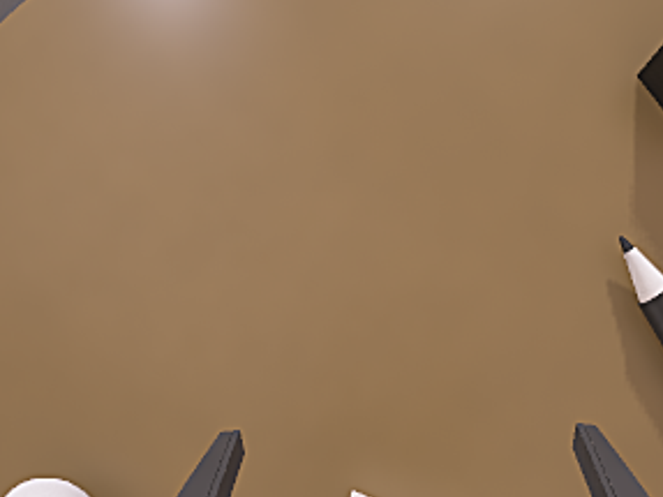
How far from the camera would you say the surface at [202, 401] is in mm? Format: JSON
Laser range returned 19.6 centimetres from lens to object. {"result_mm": 196}
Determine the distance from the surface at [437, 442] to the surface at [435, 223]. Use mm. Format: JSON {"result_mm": 76}
